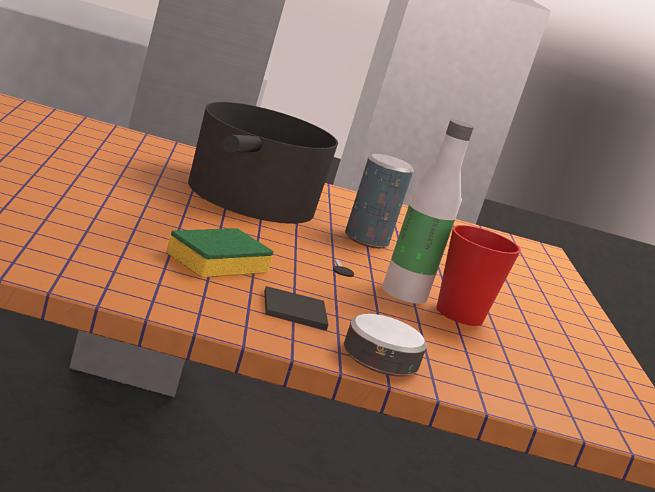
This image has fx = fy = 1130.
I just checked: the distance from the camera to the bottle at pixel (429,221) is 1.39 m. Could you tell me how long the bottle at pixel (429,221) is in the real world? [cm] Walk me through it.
Distance from the camera = 139.0 cm (as stated)
Edge pixels: (402, 300), (462, 121)
Size in the image = sqrt((462 - 402)^2 + (300 - 121)^2) = 189 px
Real size = distance from the camera * size in the image / focal length = 139.0 * 189 / 1130 = 23.2 cm
